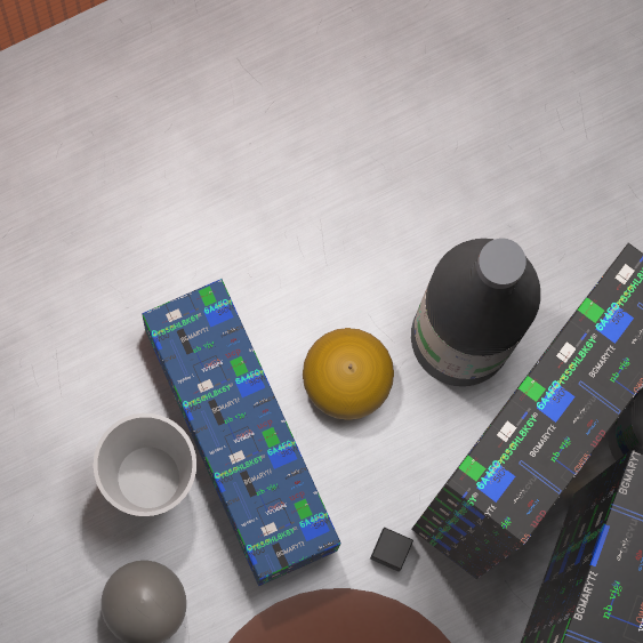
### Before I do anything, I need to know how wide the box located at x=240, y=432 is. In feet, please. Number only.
0.2

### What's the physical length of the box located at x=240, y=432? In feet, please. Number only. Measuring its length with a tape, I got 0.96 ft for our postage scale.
0.7

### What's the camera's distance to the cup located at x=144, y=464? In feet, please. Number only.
6.3

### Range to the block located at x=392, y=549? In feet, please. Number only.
6.2

